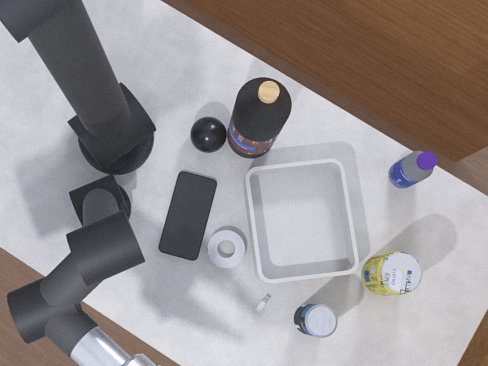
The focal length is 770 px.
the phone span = 0.15 m
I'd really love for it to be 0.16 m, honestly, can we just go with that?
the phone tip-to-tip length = 0.15 m
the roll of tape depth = 1.37 m
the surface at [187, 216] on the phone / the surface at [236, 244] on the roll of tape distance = 0.1 m
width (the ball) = 0.06 m
